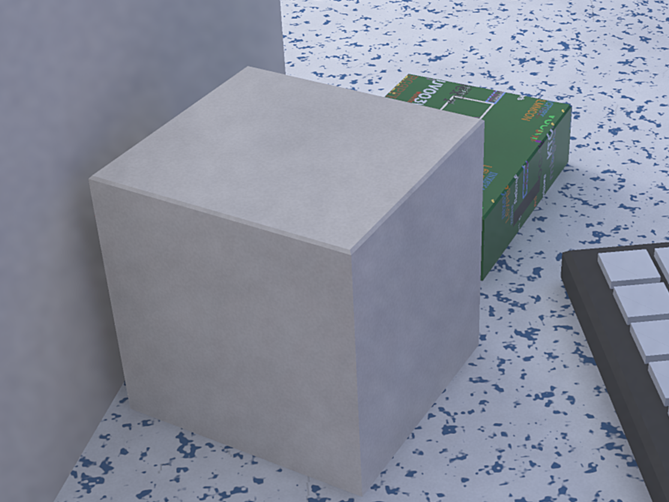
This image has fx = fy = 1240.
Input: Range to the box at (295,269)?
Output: 307mm
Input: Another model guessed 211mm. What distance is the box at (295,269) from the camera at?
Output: 307mm
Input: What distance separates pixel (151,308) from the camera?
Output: 344mm
